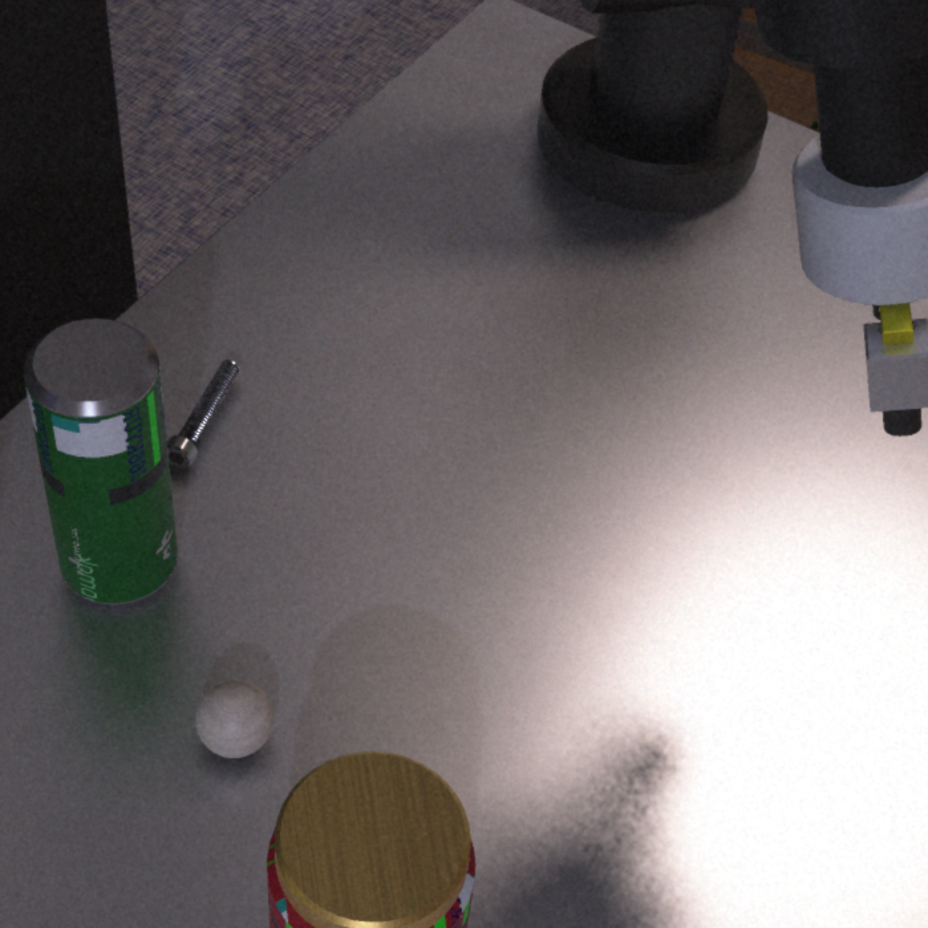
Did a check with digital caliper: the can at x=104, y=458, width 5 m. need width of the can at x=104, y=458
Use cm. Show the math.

5 m can't be right, so I'll go by the picture.
Distance ≈ 70.3 cm
Endpoints: (41, 472), (167, 451)
Span in pixels = √((167 − 41)² + (472 − 451)²) = 128 px
Focal length ≈ 1710 px
True span = distance × span in pixels ÷ focal length = 70.3 × 128 ÷ 1710 = 5.3 cm
